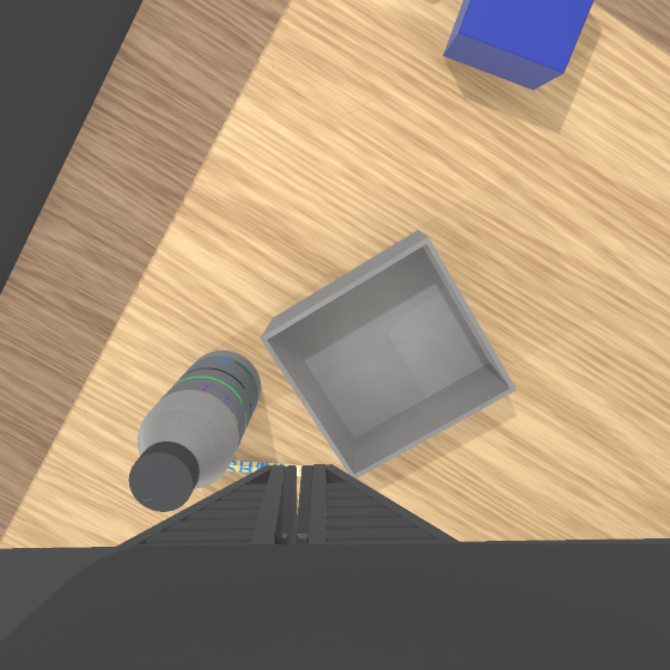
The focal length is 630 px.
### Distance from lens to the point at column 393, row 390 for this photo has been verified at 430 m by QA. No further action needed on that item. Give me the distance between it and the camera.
About 430 millimetres, going by the photo. Is 430 m a typo?

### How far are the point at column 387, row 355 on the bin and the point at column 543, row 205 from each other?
139 millimetres

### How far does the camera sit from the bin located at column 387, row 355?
425 millimetres

